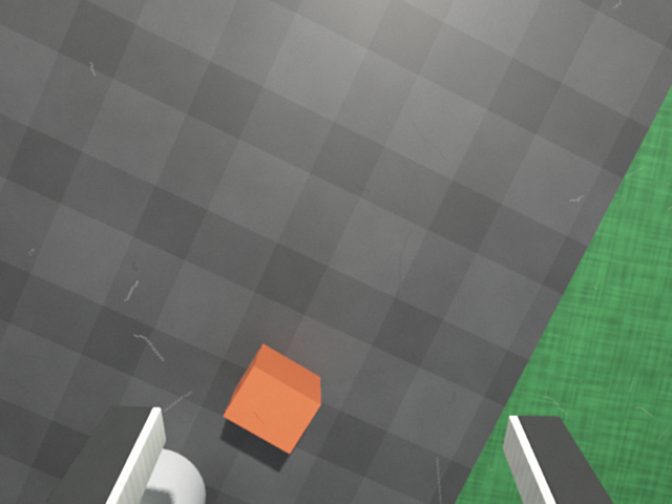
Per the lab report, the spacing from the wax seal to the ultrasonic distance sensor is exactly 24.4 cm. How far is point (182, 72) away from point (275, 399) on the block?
Approximately 14.5 cm
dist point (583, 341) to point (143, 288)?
Approximately 20.8 cm
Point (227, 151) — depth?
Approximately 21.8 cm
